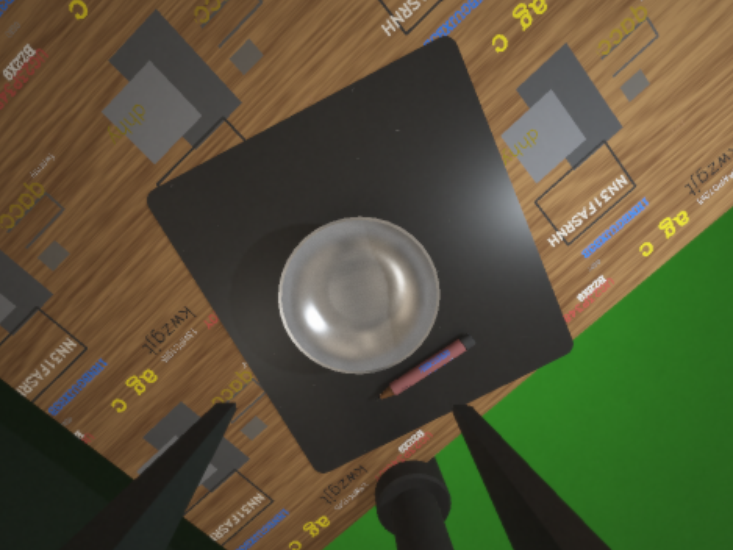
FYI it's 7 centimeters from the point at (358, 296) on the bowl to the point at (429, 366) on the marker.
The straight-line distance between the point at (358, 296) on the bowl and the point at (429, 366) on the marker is 7 centimeters.
